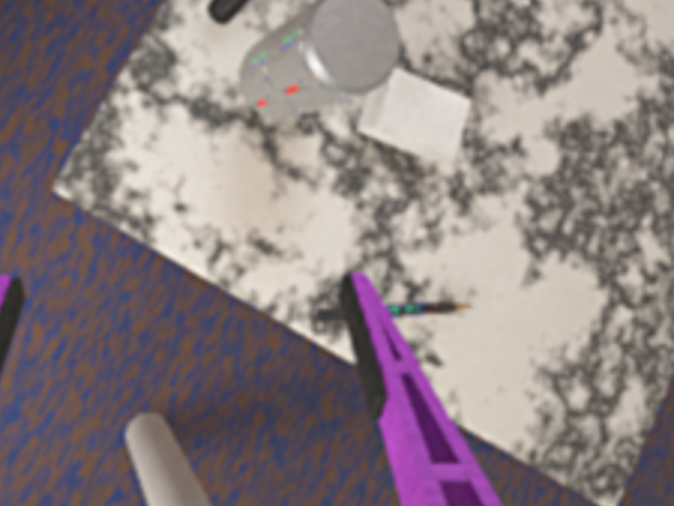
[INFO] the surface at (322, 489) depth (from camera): 1.422 m
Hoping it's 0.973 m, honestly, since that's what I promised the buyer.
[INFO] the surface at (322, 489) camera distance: 1.422 m
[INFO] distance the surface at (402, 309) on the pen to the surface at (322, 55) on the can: 0.247 m
